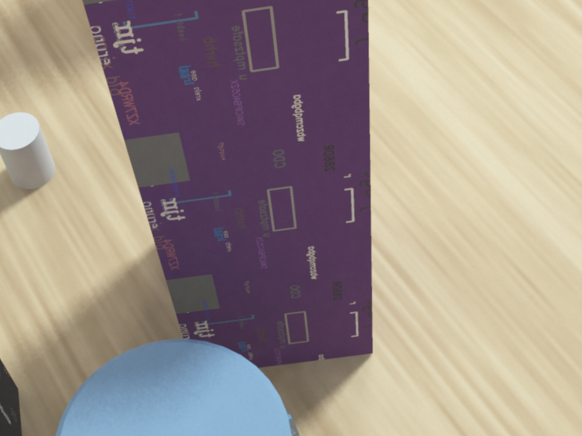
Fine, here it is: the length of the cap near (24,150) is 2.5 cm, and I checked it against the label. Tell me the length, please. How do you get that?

Actual span ~ 2.5 cm, as given
No estimate is needed, so the answer is 2.5 cm.
